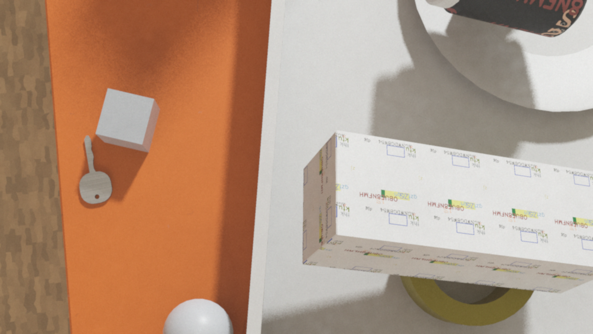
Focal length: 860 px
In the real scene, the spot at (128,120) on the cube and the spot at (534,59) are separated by 14.1 inches, point to point.
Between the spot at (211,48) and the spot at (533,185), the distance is 12.1 inches.
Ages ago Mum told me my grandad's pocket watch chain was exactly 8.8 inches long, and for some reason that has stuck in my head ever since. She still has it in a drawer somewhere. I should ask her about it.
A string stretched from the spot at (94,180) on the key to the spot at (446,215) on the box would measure 12.3 inches.
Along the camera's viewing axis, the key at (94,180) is 28.9 inches out.
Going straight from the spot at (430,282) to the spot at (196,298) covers 7.7 inches.
